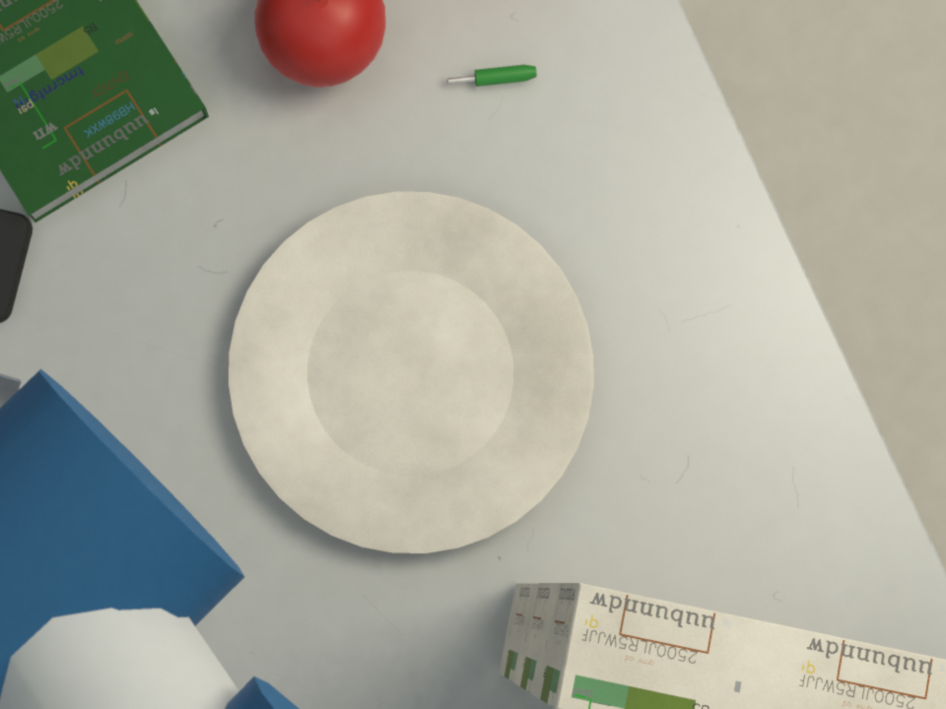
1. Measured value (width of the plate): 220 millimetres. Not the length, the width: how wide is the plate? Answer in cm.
22
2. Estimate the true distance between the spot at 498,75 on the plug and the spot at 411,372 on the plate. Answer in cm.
19.5
